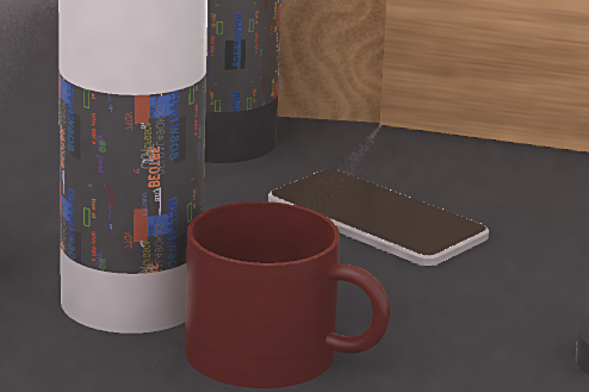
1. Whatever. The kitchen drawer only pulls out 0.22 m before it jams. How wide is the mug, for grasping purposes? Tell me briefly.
In reality, the mug is 0.12 m wide.
